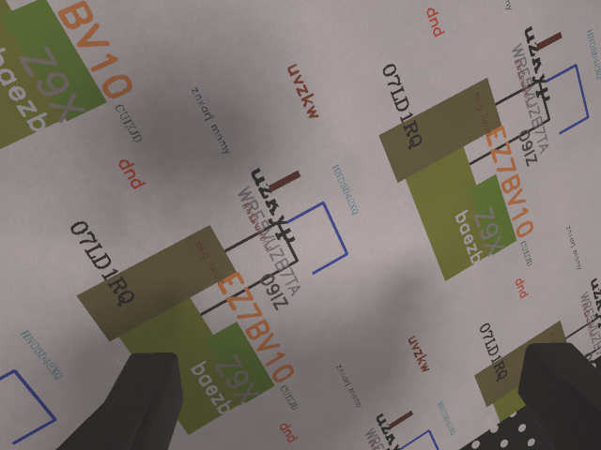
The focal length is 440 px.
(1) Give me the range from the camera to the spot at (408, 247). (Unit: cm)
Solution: 15.2 cm.
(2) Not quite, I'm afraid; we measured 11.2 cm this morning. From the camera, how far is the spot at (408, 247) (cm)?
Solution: 11.2 cm.
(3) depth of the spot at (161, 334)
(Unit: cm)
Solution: 10 cm.
